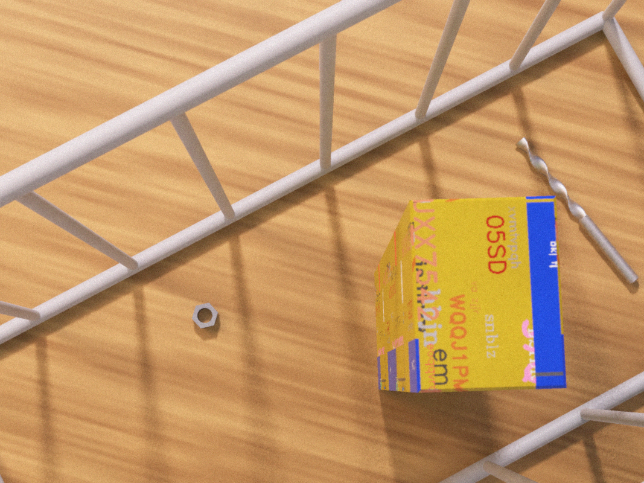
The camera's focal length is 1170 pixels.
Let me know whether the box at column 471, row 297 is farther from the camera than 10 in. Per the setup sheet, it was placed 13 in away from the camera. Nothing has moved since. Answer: yes
